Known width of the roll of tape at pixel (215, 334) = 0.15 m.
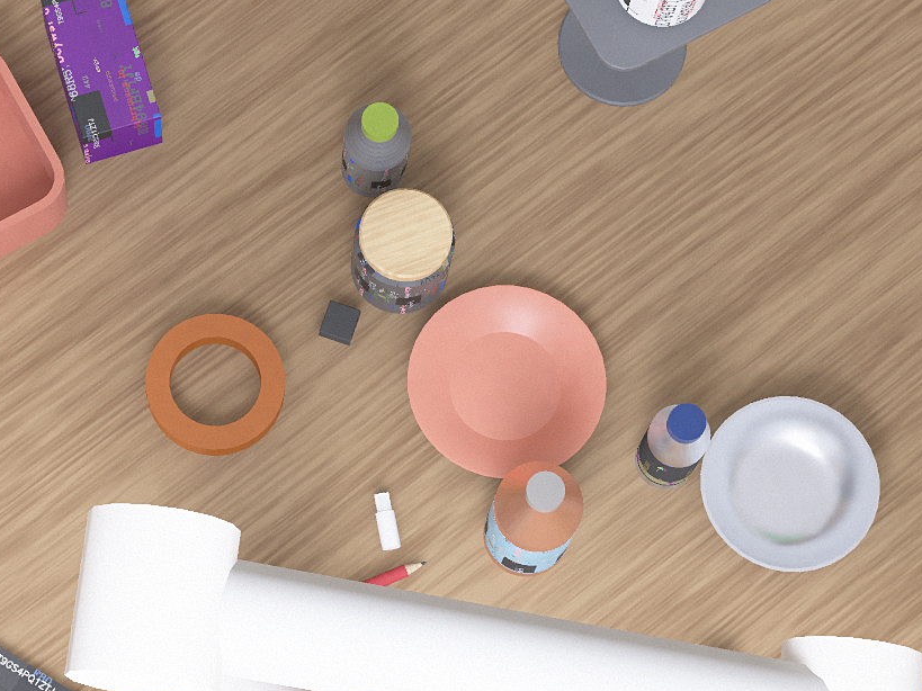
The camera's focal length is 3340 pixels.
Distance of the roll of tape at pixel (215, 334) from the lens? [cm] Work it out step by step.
Real size ≈ 15.0 cm (as stated)
Opposite edges: (145, 384), (284, 384)
Size in pixels = 284 - 145 = 139 px
Distance from the camera = focal length × real size / size in pixels = 3340 × 15.0 / 139 = 360.4 cm
